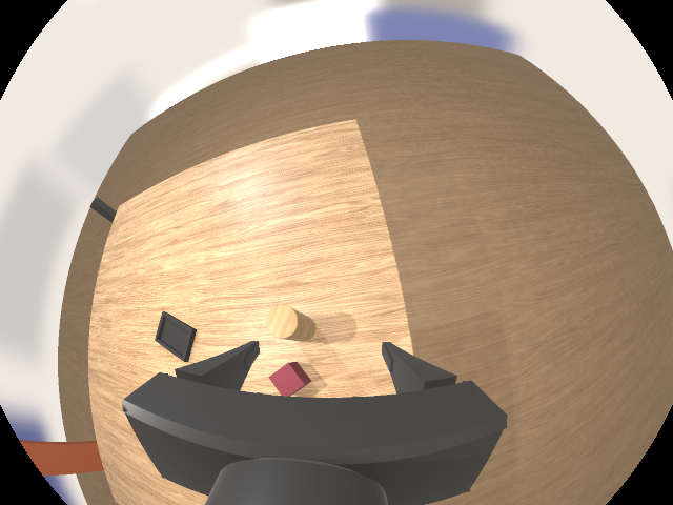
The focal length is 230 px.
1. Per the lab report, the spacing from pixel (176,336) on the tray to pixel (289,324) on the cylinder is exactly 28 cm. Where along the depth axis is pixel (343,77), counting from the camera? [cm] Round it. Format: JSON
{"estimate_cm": 203}
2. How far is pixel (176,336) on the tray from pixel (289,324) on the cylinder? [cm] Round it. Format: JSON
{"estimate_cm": 28}
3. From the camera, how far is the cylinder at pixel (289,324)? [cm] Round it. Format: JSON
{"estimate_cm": 24}
